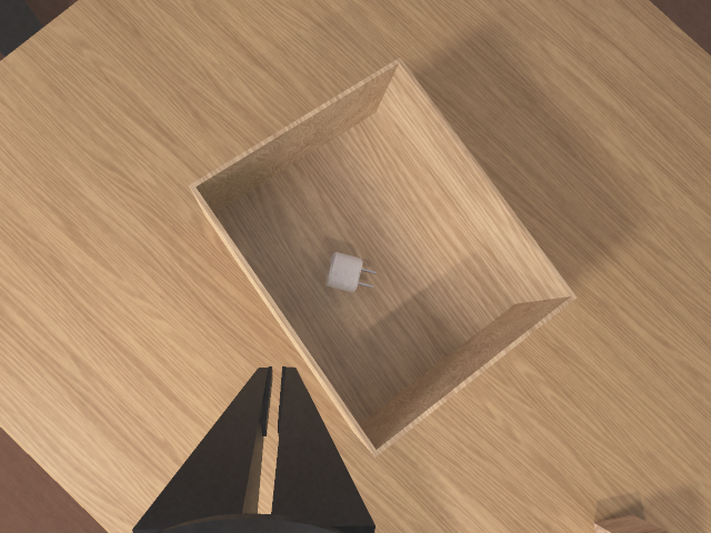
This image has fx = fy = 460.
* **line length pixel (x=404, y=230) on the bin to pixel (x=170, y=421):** 26.7 cm
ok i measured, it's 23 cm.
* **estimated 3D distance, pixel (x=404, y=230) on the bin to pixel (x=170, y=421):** 23 cm
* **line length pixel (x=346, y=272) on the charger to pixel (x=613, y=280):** 23.4 cm
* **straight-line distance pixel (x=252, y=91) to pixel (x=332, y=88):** 6.7 cm
